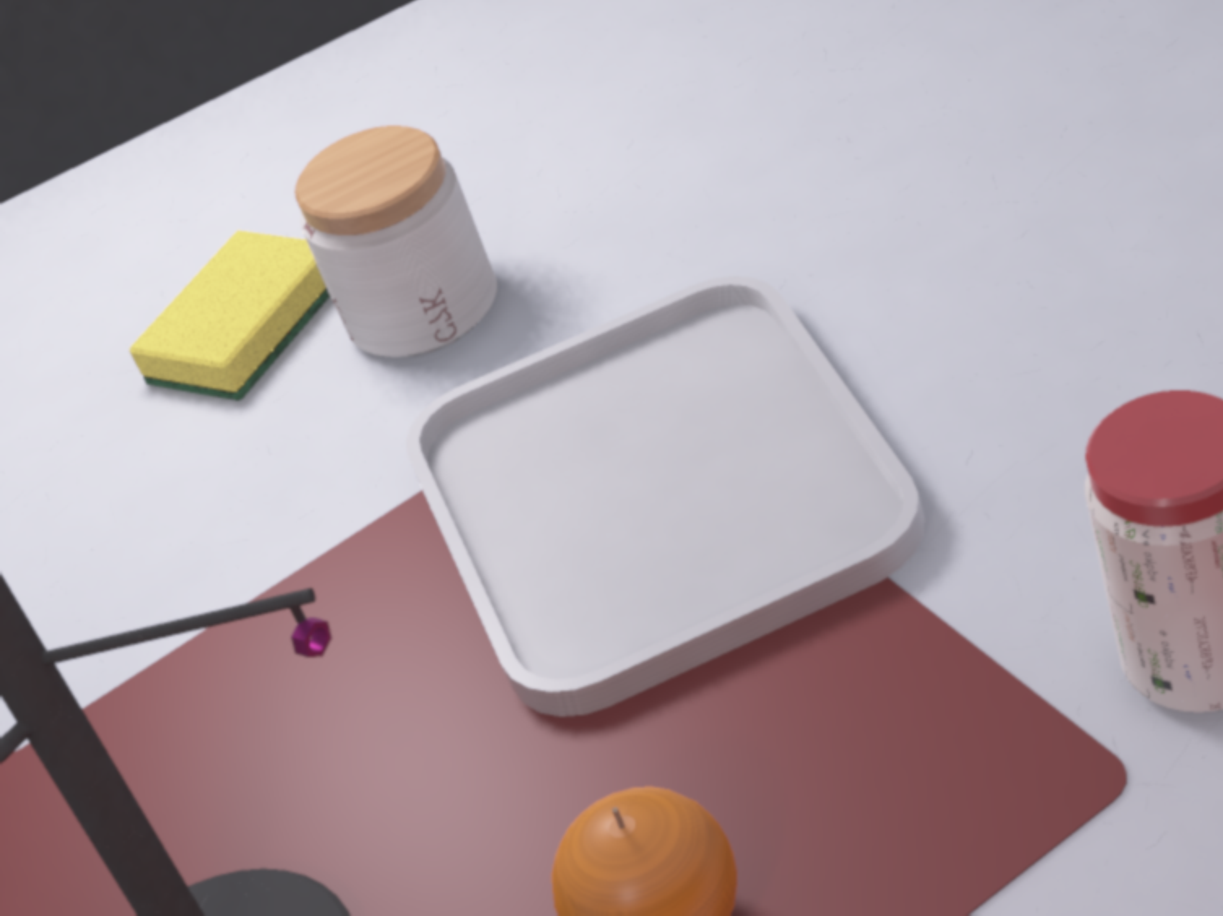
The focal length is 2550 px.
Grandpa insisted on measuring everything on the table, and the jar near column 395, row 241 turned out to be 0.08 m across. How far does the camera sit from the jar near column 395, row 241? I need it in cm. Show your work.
True size ≈ 8.0 cm (as stated)
Opposite edges: (322, 273), (469, 209)
Size in the image = √((469 − 322)² + (273 − 209)²) = 160 px
Depth = focal length × true size ÷ size in the image = 2550 × 8.0 ÷ 160 = 127.5 cm
